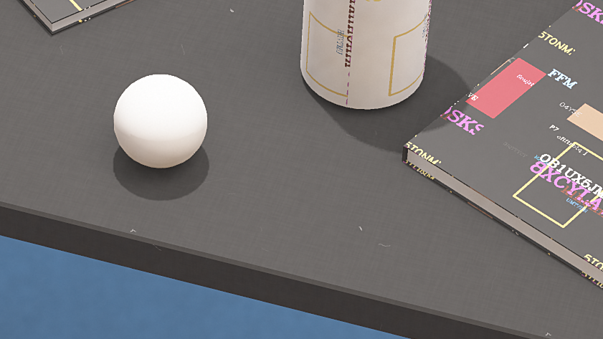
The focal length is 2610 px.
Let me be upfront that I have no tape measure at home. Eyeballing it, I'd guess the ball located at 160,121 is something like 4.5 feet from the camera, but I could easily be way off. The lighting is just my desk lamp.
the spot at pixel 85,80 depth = 5.4 feet
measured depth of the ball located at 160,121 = 5.1 feet
